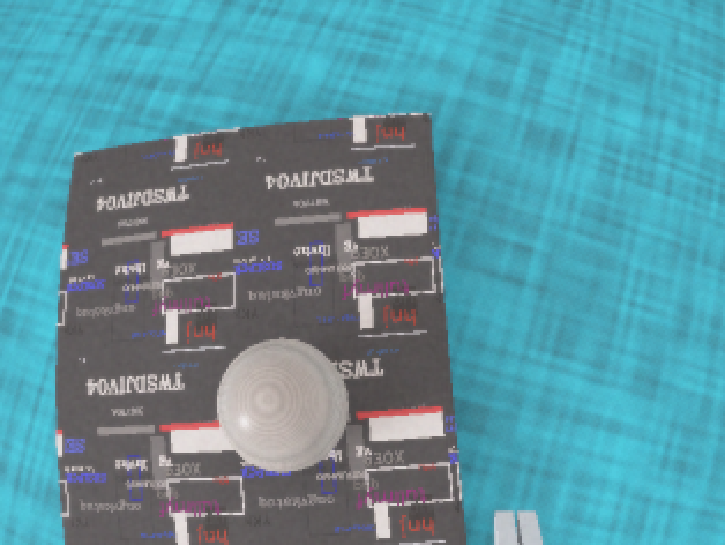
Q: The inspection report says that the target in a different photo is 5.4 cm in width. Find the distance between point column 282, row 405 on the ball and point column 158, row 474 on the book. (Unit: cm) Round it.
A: 8 cm
